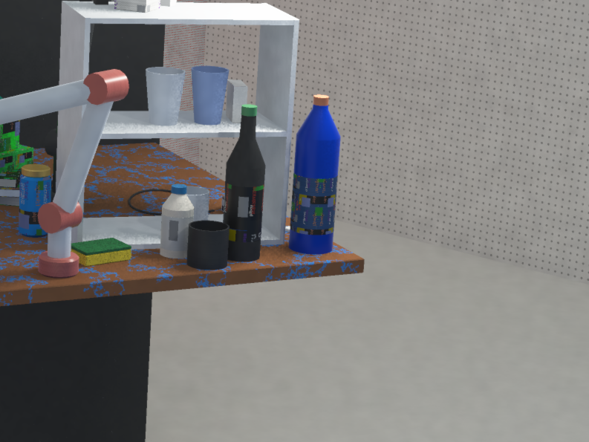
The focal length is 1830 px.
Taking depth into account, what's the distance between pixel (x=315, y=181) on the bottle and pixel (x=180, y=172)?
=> 69 cm
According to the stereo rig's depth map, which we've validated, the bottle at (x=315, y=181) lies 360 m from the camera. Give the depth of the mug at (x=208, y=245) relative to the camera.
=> 347 cm
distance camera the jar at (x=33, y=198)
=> 360 cm
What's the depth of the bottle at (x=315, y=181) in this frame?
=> I think there's been a mix-up: it looks like 360 cm, not 360 m.
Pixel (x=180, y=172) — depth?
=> 422 cm
